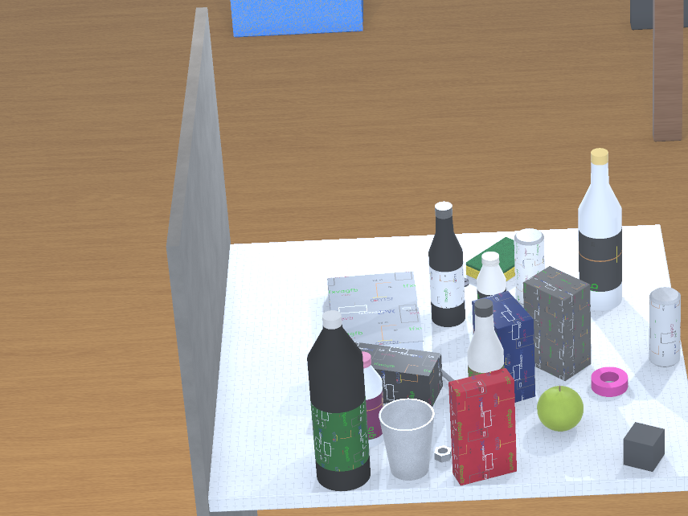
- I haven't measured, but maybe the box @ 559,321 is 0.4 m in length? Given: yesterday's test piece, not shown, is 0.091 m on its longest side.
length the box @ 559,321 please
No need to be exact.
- 0.2 m.
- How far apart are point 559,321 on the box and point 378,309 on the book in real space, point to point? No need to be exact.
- 0.4 m.
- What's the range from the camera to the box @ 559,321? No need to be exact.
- 4.4 m.
